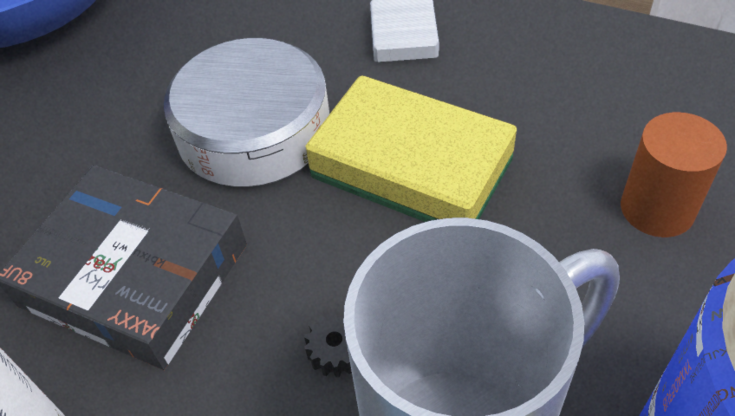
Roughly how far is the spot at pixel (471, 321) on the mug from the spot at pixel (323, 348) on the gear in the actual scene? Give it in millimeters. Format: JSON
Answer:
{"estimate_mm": 73}
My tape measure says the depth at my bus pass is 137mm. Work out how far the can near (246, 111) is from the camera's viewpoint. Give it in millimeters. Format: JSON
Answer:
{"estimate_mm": 382}
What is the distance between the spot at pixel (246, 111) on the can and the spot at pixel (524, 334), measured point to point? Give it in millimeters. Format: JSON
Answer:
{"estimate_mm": 188}
